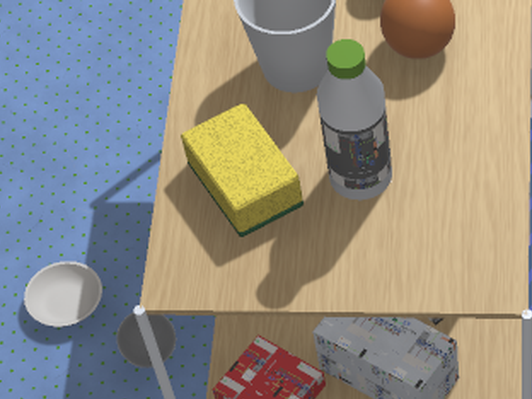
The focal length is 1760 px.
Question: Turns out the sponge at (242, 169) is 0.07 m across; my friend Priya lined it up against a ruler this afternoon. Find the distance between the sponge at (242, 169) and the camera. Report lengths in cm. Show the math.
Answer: Real size ≈ 7.0 cm (your figure)
Endpoints: (210, 192), (275, 145)
Size in the image = √((275 − 210)² + (192 − 145)²) = 80 px
Depth = focal length × real size ÷ size in the image = 1760 × 7.0 ÷ 80 = 154.0 cm
